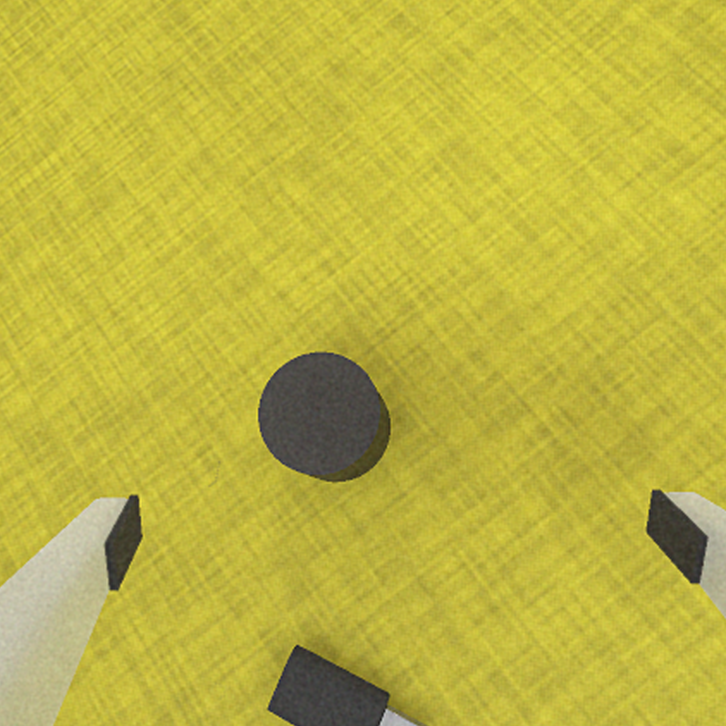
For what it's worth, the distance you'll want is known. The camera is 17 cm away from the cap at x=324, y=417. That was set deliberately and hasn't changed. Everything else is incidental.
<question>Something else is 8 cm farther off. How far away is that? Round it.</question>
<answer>25 cm.</answer>
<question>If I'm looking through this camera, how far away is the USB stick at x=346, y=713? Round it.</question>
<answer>17 cm.</answer>
